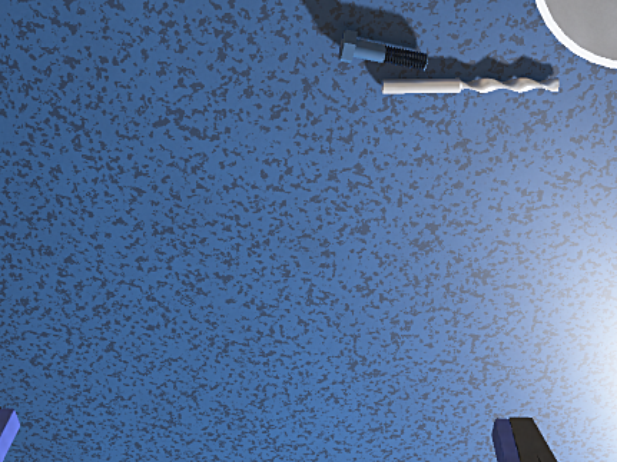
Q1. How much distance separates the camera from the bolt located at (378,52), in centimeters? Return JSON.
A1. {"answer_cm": 27.2}

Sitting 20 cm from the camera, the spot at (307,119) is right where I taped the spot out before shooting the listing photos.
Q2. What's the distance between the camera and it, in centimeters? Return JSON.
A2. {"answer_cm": 20}

